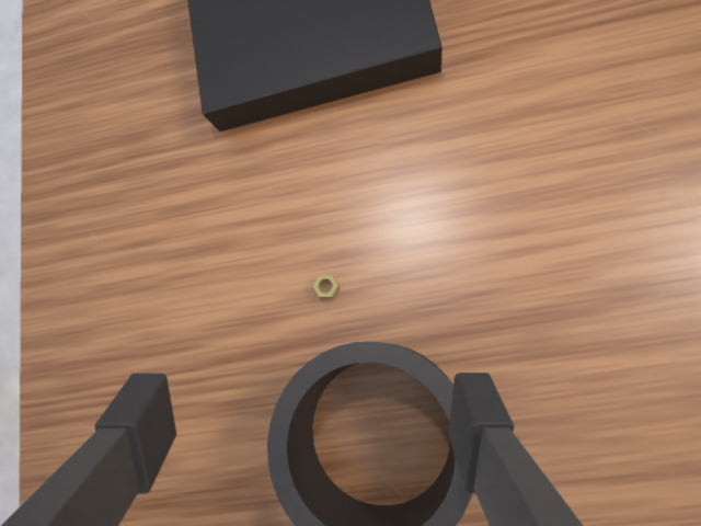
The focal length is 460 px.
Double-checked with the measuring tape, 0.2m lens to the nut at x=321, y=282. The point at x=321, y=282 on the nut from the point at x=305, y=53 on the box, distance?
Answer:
0.101m
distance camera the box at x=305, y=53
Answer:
0.204m
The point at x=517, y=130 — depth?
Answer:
0.2m
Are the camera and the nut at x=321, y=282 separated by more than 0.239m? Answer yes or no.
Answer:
No
